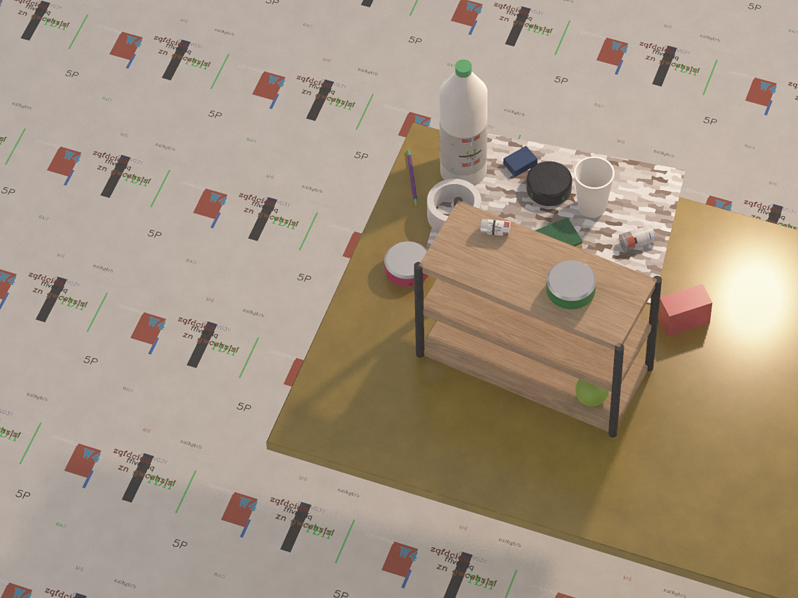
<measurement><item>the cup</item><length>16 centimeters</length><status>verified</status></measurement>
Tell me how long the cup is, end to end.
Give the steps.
Physical size = 16.0 cm (from the question)
Answer: 16.0 cm
